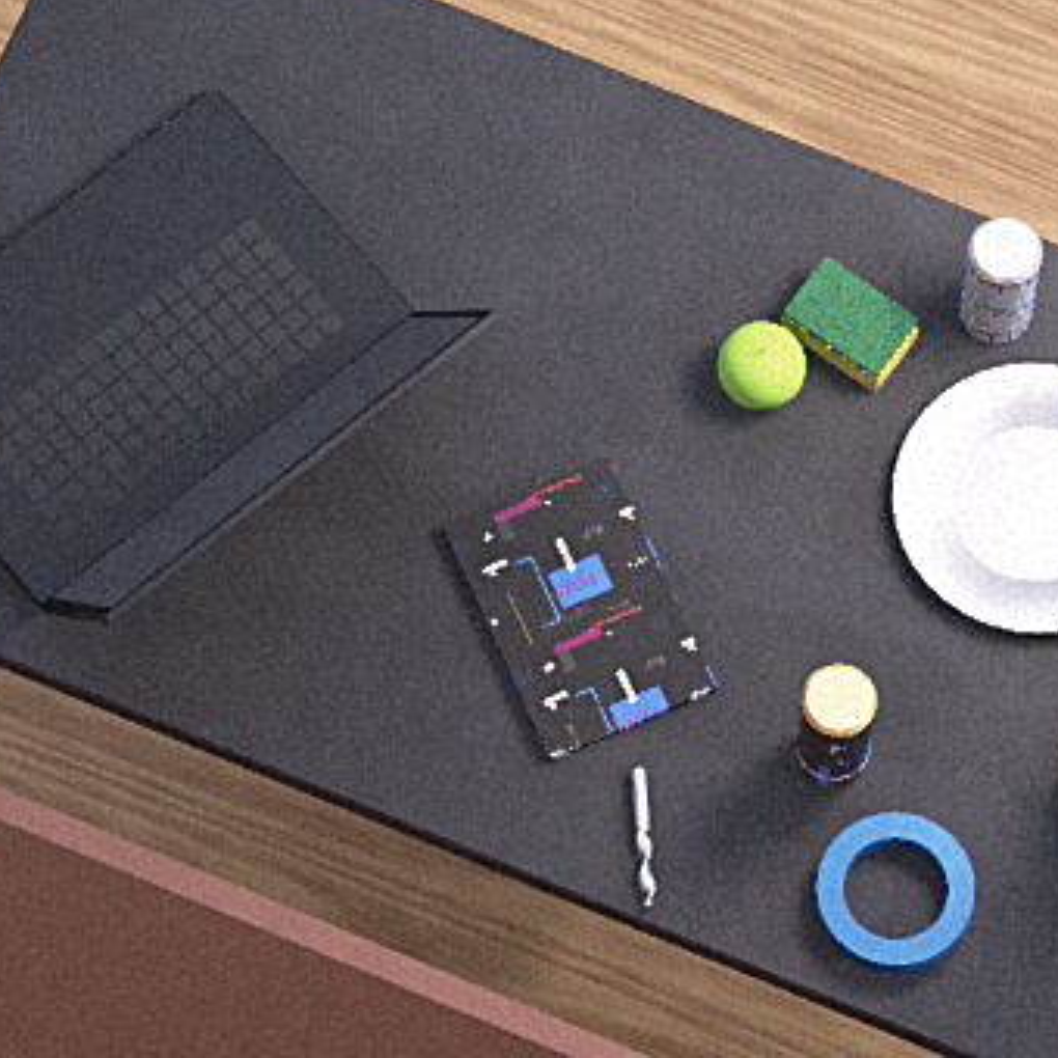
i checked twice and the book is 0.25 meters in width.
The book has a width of 0.25 meters.
